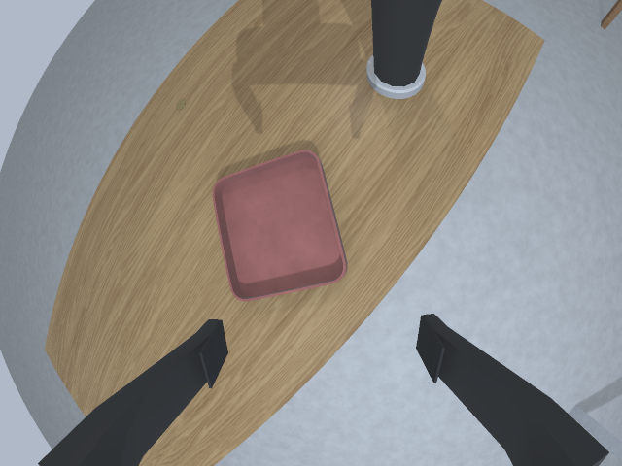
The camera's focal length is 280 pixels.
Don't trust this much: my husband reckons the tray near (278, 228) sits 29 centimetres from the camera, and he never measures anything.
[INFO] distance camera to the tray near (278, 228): 39 centimetres
